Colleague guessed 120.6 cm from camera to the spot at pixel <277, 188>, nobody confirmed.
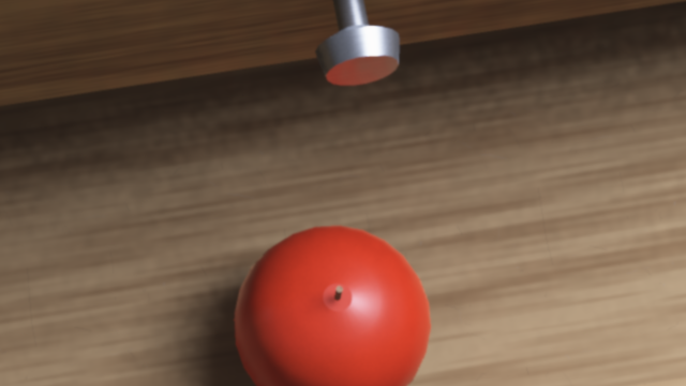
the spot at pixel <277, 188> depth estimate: 87.1 cm
